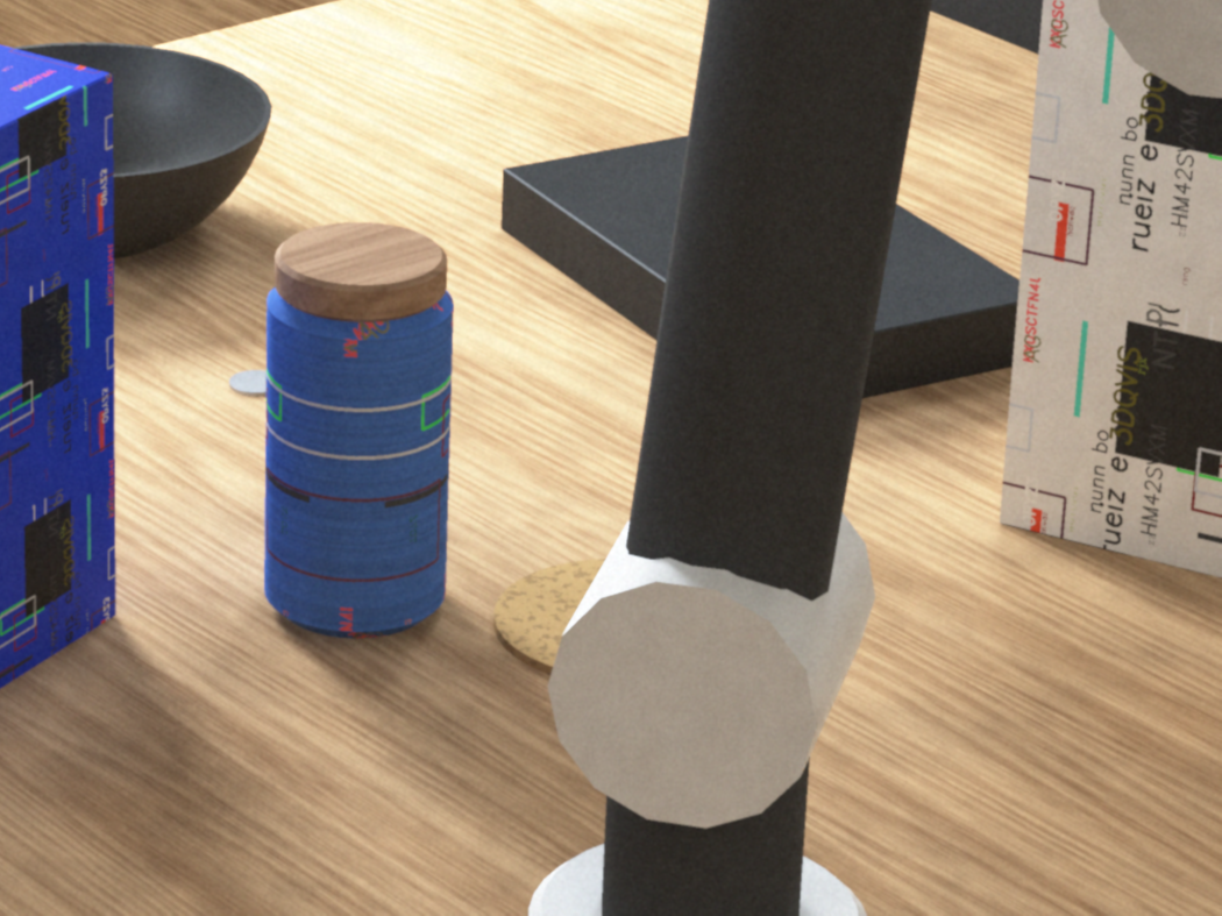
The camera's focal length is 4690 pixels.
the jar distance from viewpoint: 1.7 m
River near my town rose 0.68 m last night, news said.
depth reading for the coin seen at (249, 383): 2 m
